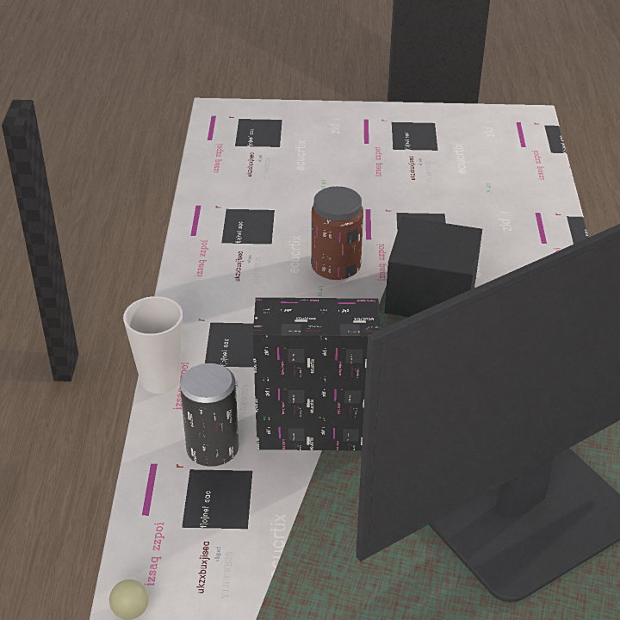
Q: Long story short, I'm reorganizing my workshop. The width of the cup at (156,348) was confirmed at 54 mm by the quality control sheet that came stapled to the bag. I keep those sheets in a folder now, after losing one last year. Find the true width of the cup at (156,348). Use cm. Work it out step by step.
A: Actual size ~ 5.4 cm, as given
Answer: 5.4 cm
